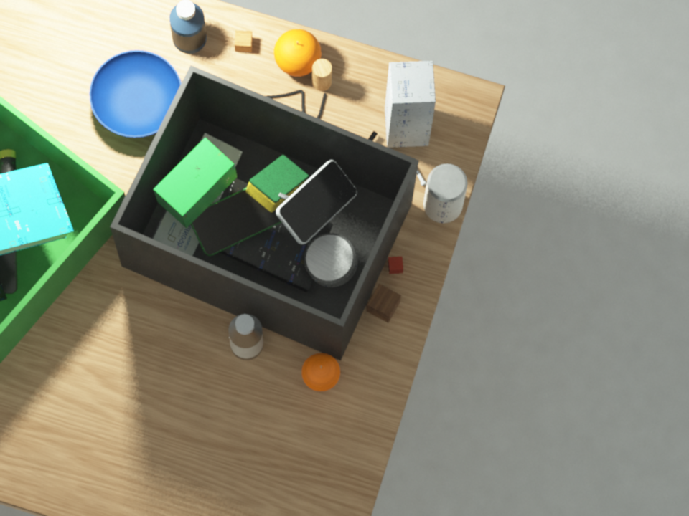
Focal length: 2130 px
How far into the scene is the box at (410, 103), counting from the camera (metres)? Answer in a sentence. The depth is 3.44 meters.
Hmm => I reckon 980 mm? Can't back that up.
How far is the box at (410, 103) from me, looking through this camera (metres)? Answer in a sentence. It's roughly 3.44 meters from the lens.
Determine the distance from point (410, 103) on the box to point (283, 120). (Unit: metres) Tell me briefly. Straight line: 0.21 meters.
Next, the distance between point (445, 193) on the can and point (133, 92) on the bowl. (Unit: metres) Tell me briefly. ~0.58 meters
